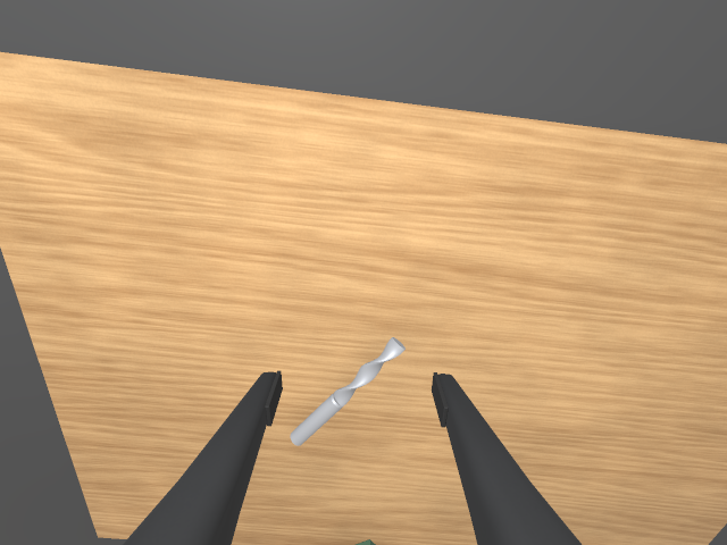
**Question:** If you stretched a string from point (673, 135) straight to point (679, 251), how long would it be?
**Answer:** 0.049 metres

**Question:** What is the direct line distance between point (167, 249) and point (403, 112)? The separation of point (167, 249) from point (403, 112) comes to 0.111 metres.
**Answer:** 0.111 metres

